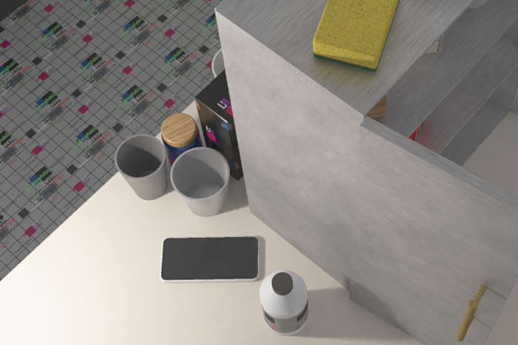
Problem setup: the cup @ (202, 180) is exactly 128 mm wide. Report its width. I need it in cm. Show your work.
True span = 12.8 cm (given)
Answer: 12.8 cm
